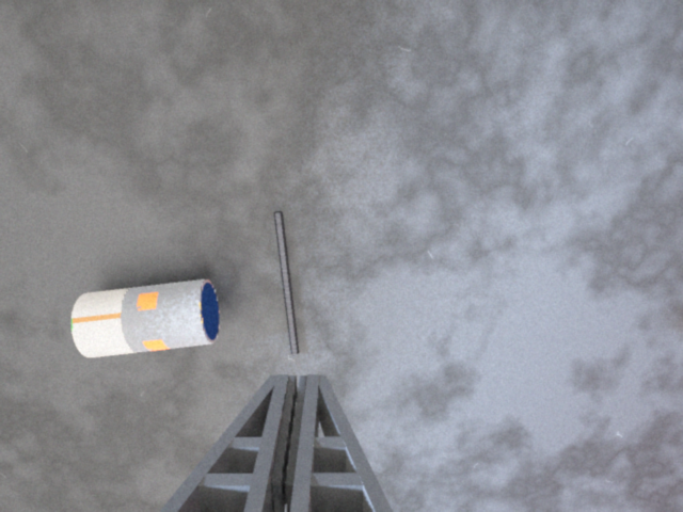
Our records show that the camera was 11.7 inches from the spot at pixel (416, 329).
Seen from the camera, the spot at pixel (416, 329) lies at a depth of 11.7 inches.
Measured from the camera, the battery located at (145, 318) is 10 inches away.
